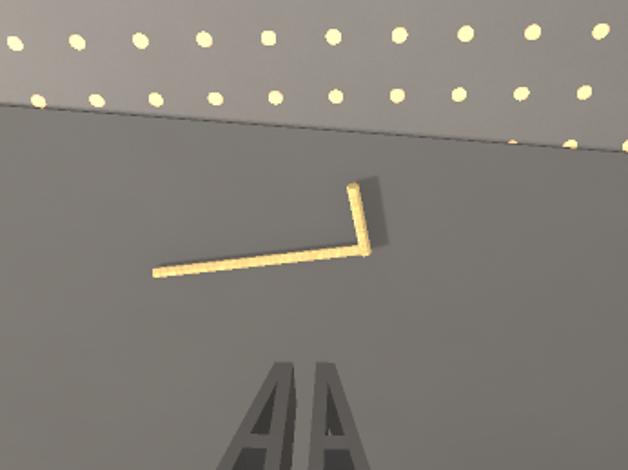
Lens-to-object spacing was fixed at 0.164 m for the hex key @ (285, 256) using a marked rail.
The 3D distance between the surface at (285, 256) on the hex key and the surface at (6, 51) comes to 0.087 m.
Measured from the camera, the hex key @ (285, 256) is 0.164 m away.
